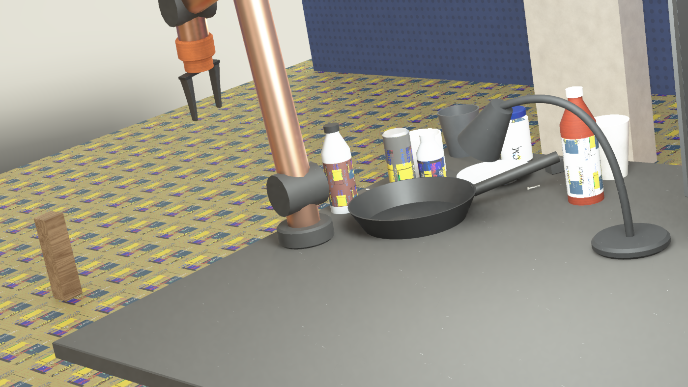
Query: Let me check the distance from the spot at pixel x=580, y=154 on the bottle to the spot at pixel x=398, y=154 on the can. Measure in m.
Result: 0.4 m
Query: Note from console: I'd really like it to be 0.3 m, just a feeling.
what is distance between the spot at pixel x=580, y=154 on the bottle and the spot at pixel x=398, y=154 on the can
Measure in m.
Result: 0.4 m
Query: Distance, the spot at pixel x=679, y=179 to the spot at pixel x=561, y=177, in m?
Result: 0.2 m
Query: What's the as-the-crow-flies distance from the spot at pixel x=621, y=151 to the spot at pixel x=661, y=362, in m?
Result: 0.8 m
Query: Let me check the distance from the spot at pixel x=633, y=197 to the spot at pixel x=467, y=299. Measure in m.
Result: 0.5 m
